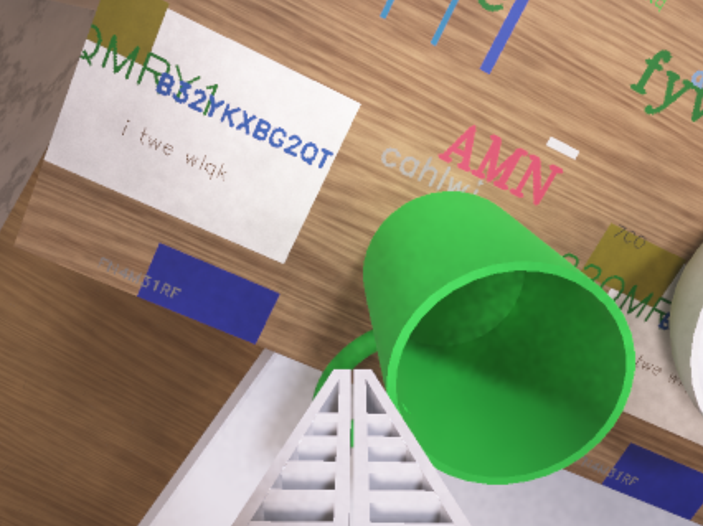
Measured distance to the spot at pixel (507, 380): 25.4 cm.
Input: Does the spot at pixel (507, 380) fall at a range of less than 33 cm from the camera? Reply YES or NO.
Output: YES
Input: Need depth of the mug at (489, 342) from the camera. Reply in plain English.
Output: 28.5 cm from the camera.
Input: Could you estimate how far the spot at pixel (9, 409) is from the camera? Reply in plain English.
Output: That's 101.2 cm.
